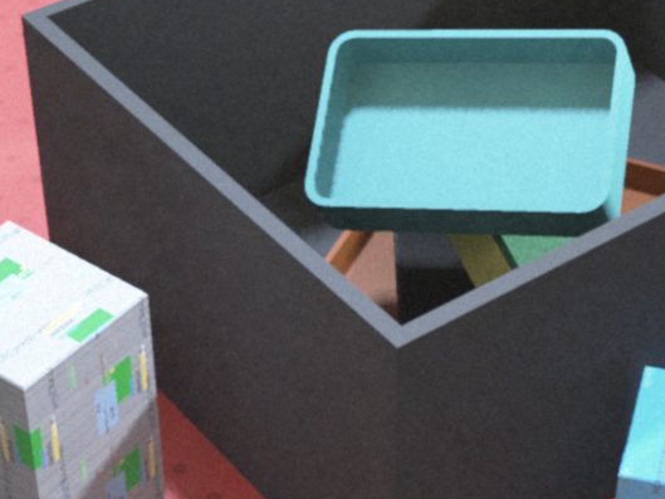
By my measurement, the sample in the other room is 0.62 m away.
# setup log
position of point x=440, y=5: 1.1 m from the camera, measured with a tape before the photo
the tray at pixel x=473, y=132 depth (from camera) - 0.937 m.
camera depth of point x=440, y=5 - 1.1 m.
